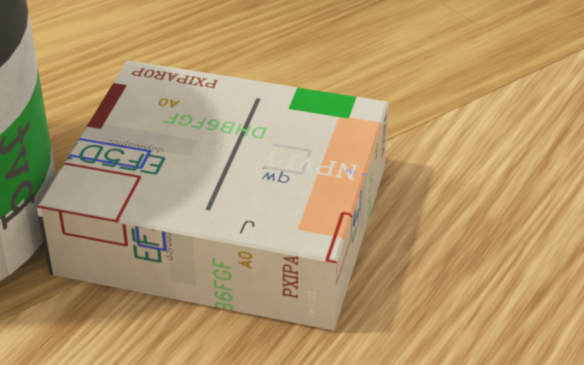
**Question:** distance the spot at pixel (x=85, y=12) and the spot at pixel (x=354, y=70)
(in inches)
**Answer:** Approximately 4.3 in.

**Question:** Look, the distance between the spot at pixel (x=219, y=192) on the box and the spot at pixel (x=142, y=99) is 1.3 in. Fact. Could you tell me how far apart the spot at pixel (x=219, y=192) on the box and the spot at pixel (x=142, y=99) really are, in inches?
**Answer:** 1.3 in.

